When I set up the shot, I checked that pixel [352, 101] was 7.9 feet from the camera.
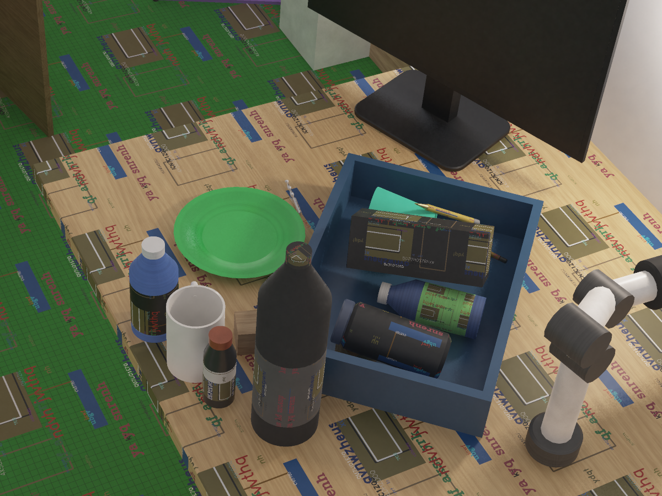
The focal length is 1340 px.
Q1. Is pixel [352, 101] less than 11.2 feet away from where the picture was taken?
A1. Yes

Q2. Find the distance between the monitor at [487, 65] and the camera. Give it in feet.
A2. 7.3 feet

